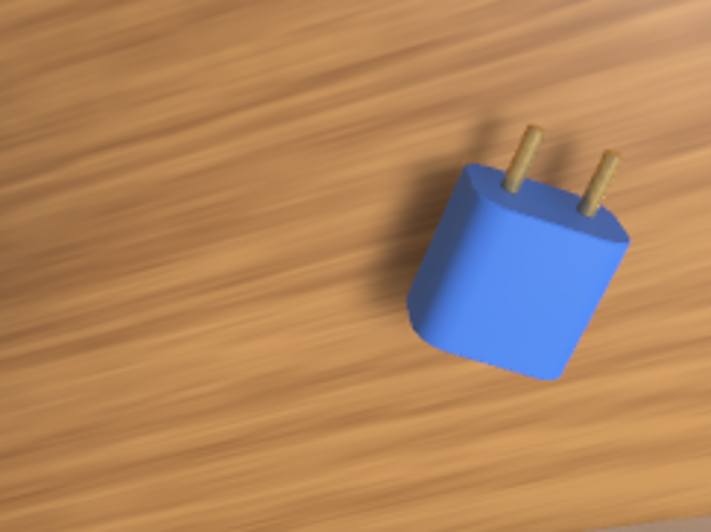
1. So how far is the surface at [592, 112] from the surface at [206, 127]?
Roughly 9.1 cm
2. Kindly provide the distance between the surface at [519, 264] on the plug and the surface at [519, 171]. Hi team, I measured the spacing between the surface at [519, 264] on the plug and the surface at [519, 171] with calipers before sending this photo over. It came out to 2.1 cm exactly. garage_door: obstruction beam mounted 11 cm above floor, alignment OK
2.1 cm
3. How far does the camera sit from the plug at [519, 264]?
Roughly 22.9 cm
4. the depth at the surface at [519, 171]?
Roughly 23 cm
